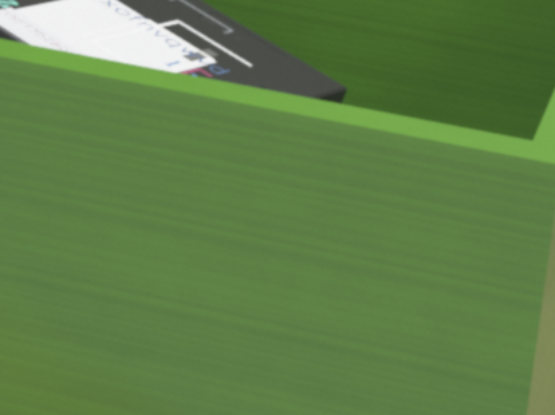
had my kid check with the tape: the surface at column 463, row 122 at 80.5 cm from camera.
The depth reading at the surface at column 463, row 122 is 80.5 cm.
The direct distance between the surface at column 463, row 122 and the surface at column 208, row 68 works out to 12.3 cm.
